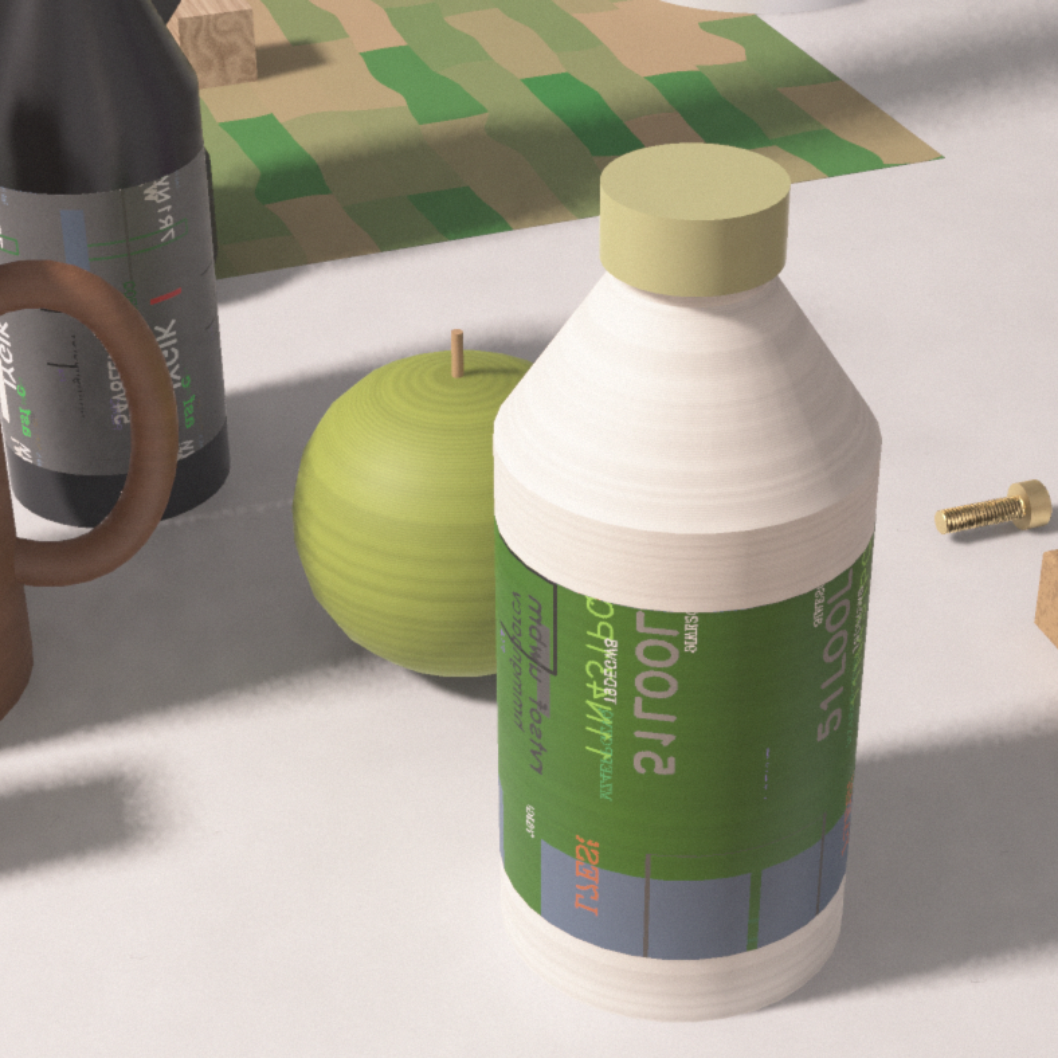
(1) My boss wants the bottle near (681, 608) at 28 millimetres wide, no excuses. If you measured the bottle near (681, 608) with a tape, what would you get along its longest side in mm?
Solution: roughly 156 millimetres
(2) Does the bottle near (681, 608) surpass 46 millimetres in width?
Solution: yes
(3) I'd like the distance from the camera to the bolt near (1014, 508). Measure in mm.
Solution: roughly 561 millimetres
